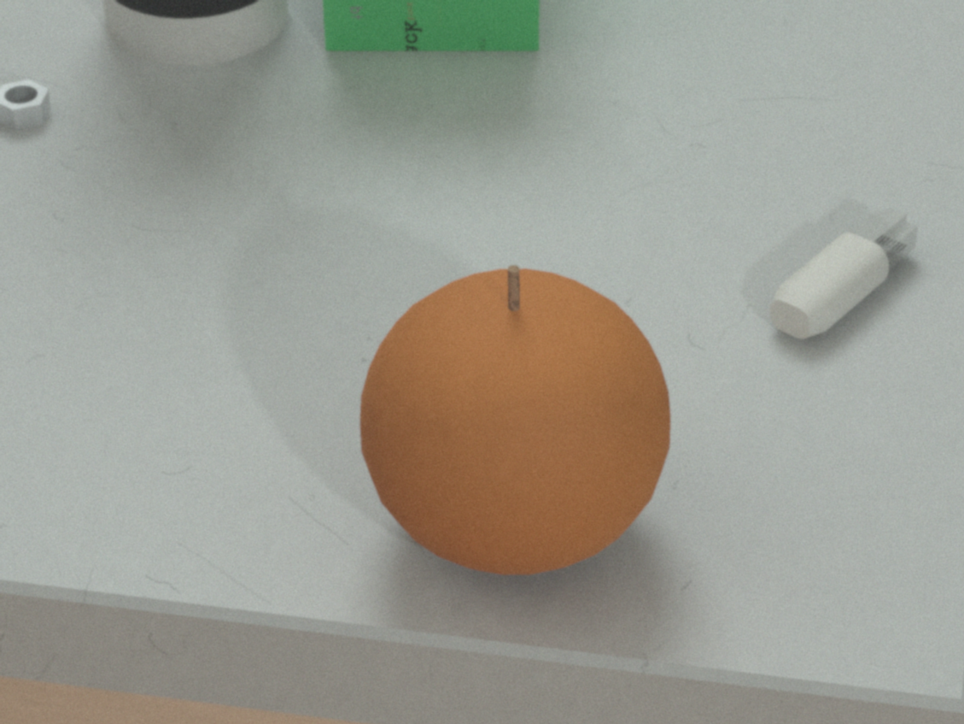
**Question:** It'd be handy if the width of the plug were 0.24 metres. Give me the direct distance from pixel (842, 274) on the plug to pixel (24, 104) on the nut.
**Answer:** around 0.225 metres

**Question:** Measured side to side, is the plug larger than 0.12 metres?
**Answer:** no

